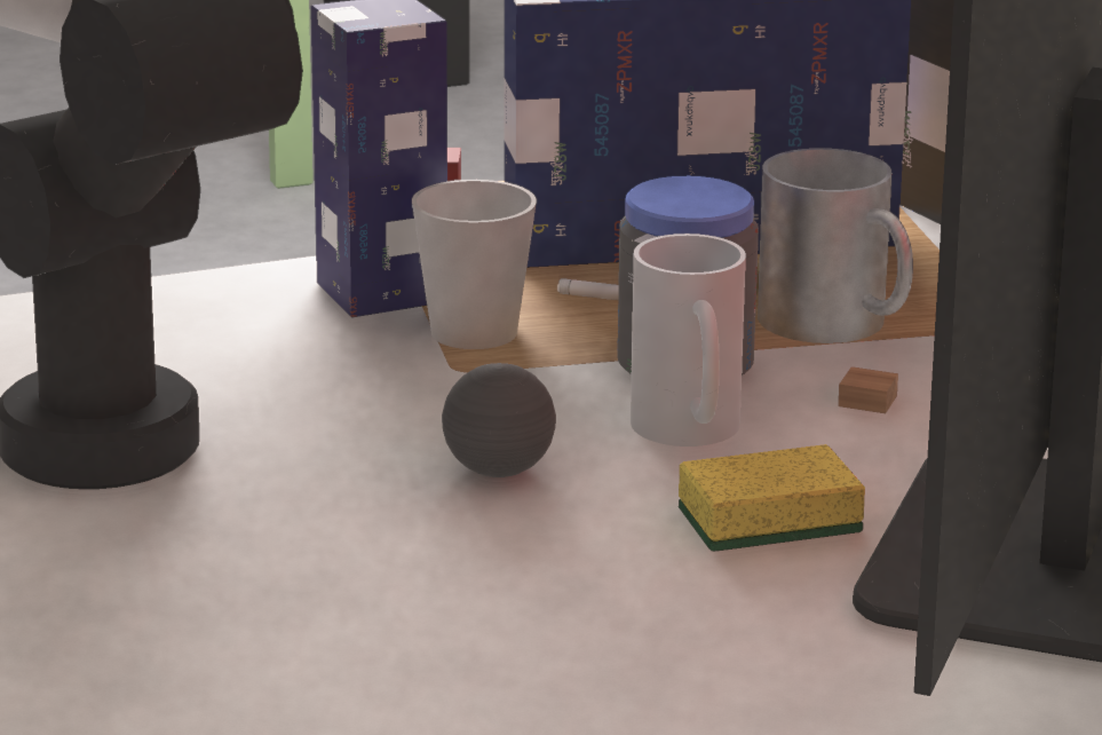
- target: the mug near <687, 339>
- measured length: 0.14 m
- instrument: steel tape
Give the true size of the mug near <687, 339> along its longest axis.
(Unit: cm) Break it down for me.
Physical size ≈ 14.0 cm, as given
Answer: 14.0 cm
